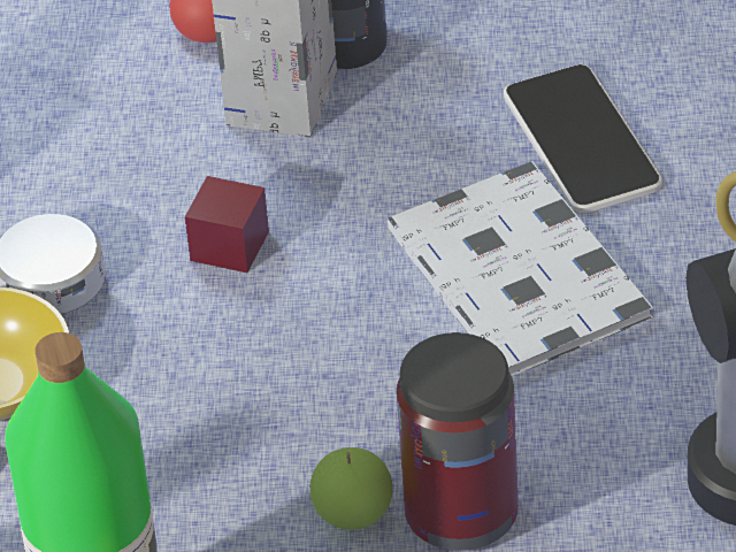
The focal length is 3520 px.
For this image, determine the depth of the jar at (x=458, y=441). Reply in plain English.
It's roughly 2.42 m from the lens.
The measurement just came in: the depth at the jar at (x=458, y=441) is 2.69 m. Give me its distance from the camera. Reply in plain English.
Using the given value, 2.69 m.
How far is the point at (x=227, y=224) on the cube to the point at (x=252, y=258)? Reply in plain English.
It comes to 0.05 m.
